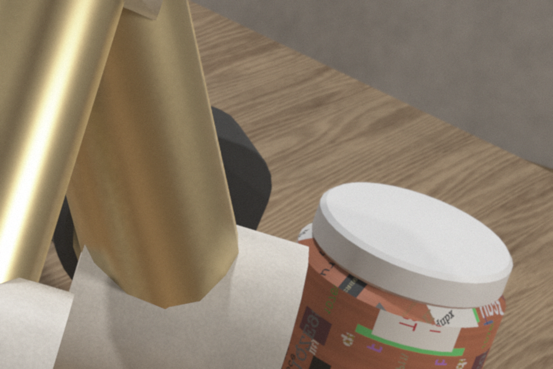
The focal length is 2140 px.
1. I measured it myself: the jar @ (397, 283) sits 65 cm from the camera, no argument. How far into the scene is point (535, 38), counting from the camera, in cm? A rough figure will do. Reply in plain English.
The depth is 313 cm.
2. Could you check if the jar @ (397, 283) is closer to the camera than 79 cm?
Yes
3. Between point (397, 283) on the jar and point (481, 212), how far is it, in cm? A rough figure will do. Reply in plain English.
32 cm
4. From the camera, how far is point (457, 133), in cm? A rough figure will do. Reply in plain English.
Depth: 105 cm.
